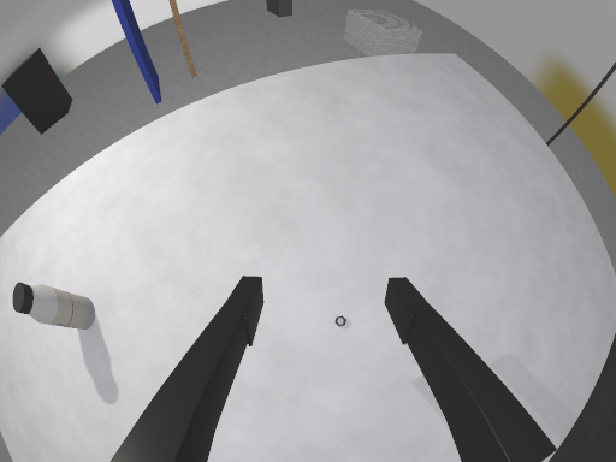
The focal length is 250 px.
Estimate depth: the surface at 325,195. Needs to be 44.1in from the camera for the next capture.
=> The camera is separated from the surface at 325,195 by 11.2in.
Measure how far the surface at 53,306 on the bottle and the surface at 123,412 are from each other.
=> Measured point to point, the surface at 53,306 on the bottle and the surface at 123,412 are 5.6in apart.
